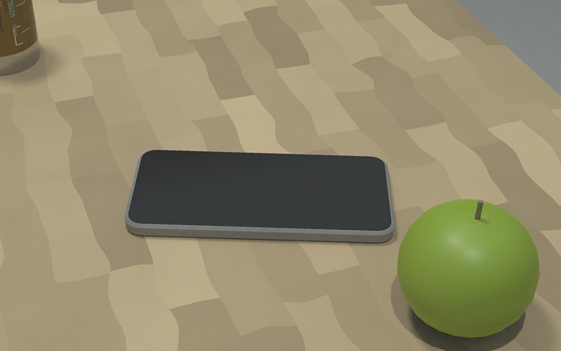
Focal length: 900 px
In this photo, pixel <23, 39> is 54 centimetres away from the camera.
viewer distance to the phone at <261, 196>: 44.8 centimetres.
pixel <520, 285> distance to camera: 35.8 centimetres.
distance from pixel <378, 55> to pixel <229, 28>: 10.1 centimetres.
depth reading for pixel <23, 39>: 54 centimetres.
